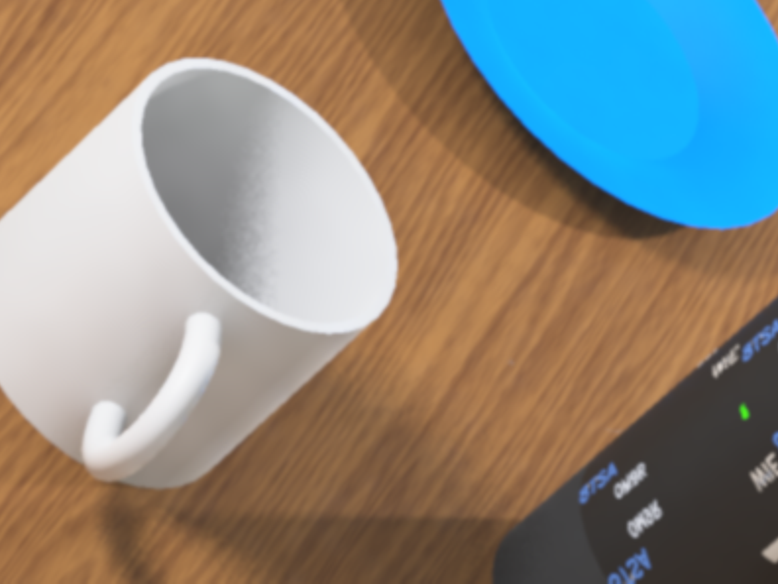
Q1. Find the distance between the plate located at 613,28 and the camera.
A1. about 2.44 m

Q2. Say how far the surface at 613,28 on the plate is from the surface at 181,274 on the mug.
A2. about 0.35 m

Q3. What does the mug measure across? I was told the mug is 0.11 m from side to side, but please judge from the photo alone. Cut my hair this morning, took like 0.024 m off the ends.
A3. about 0.12 m

